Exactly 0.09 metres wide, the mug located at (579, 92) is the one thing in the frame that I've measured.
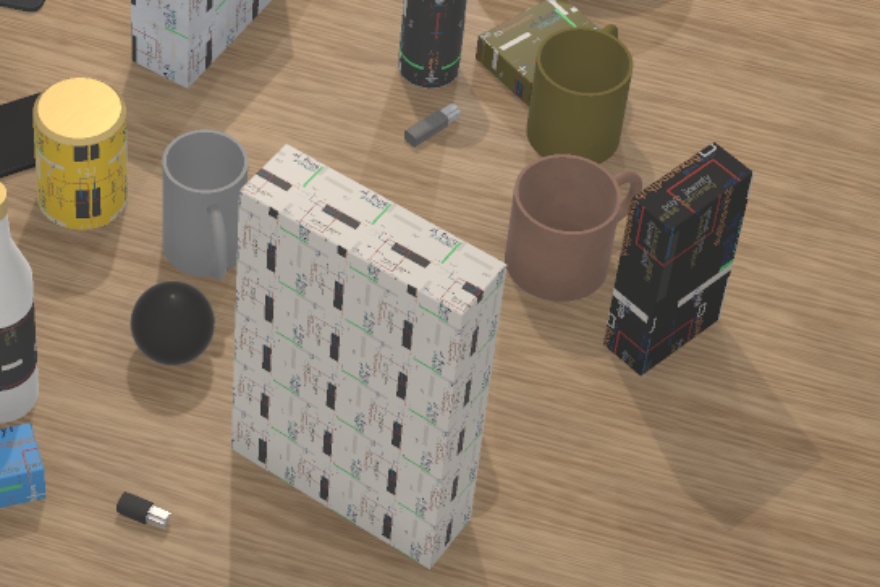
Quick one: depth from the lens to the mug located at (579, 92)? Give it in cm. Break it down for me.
True span = 9.0 cm, as given
Opposite edges: (532, 84), (627, 97)
Apparent span = sqrt((627 - 532)^2 + (97 - 84)^2) = 96 px
Focal length: about 2710 px
Depth = focal length * true span / apparent span = 2710 * 9.0 / 96 = 254.1 cm
